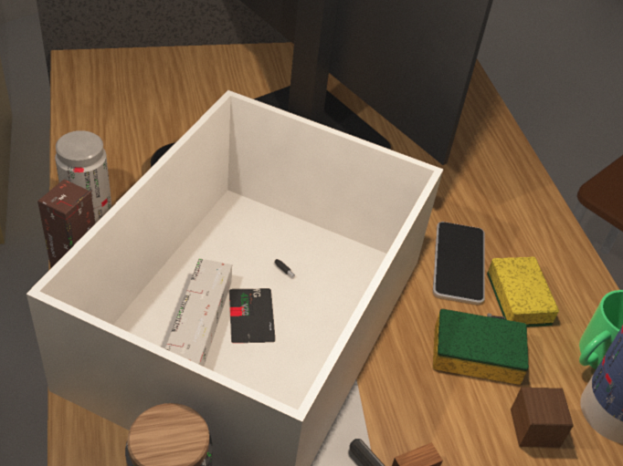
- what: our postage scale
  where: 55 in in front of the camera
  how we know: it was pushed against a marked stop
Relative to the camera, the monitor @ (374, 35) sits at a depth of 42 in.
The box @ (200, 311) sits 38 in from the camera.
